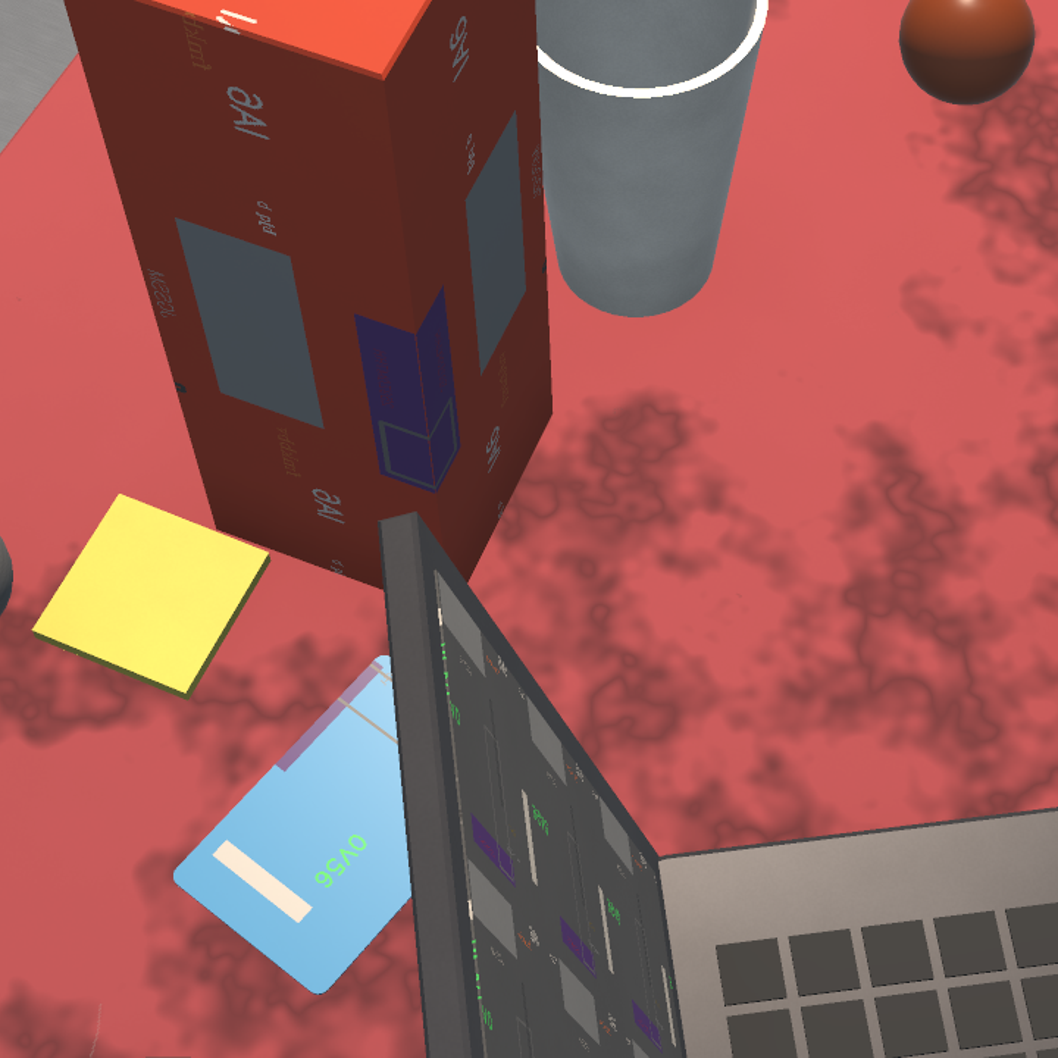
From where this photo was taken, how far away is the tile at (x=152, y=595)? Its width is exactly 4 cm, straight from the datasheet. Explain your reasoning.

True size ≈ 4.0 cm, as given
Edge pixels: (75, 564), (229, 627)
Size in pixels = √((229 − 75)² + (627 − 564)²) = 166 px
Focal length ≈ 2380 px
Distance = focal length × true size / size in pixels = 2380 × 4.0 / 166 = 57.3 cm
